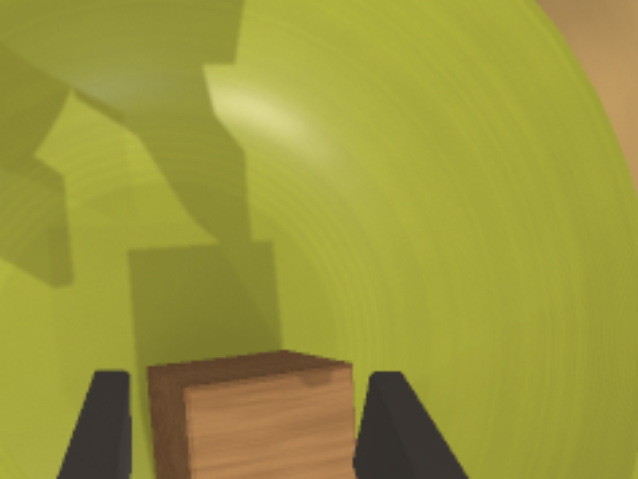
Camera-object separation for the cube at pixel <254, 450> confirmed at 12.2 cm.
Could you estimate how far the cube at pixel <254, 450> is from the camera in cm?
12.2 cm

